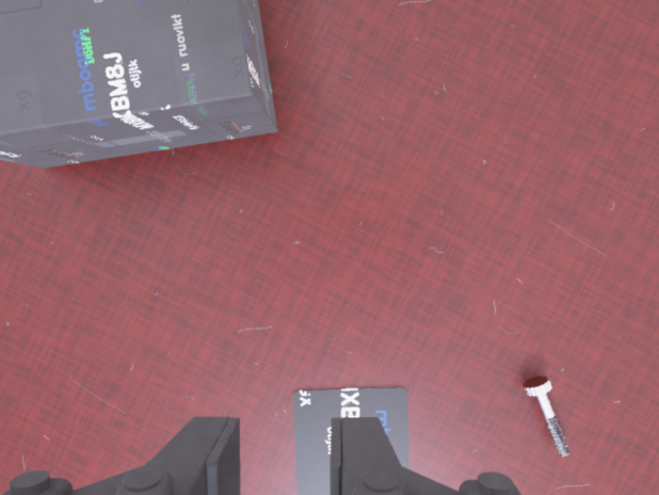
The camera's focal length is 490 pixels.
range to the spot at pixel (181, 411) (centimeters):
23.3
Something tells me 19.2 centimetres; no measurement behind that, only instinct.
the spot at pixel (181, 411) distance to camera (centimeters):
23.3
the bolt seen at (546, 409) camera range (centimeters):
22
